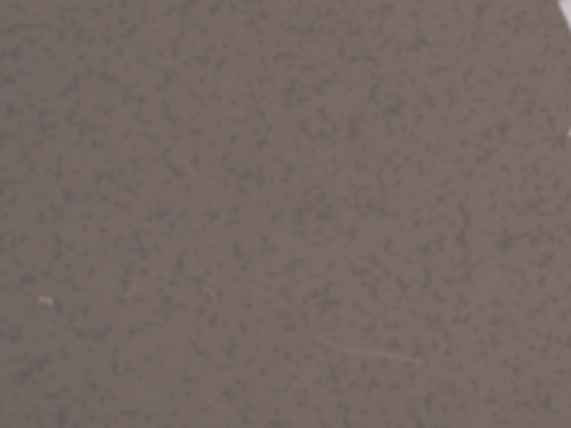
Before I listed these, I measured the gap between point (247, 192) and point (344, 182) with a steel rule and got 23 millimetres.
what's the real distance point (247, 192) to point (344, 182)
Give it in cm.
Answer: 2.3 centimetres.
